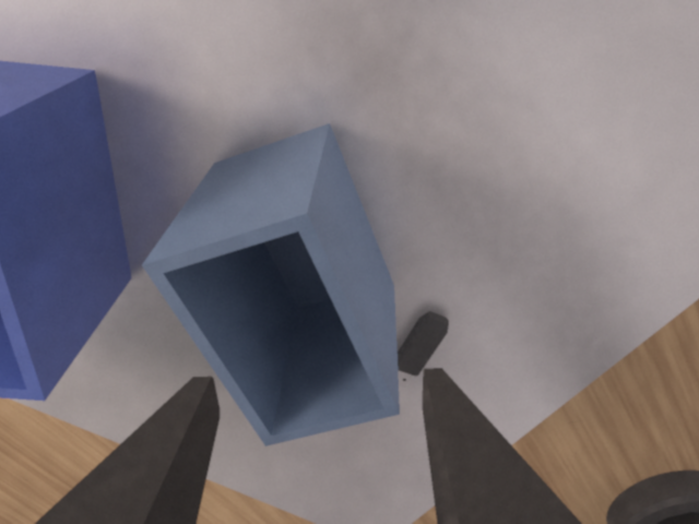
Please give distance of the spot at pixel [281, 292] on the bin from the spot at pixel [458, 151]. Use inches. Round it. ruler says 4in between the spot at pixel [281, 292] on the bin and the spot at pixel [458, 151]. 4in
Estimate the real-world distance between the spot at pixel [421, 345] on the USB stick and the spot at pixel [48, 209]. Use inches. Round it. 7in
